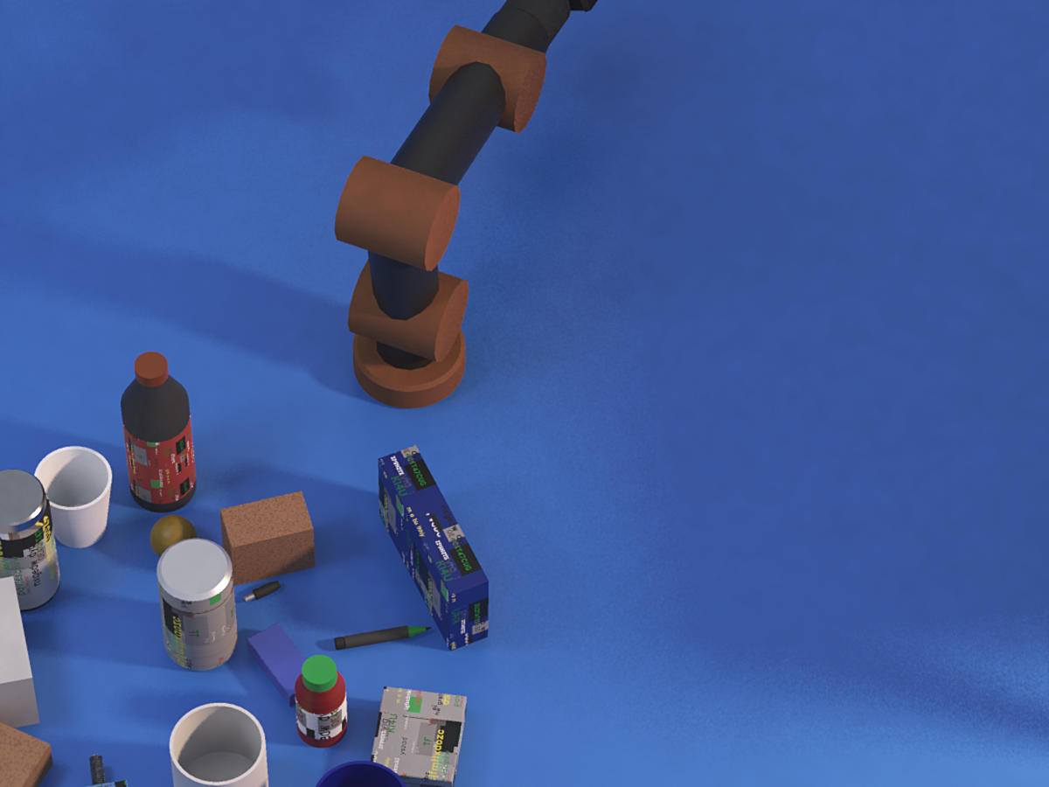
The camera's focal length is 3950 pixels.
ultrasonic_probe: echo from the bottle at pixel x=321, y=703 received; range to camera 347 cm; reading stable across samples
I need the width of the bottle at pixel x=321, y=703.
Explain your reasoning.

Depth ~ 347.0 cm, as given
Opposite edges: (296, 702), (345, 700)
Span in pixels = sqrt((345 - 296)**2 + (702 - 700)**2) = 49 px
Actual span = depth * span in pixels / focal length = 347.0 * 49 / 3950 = 4.3 cm
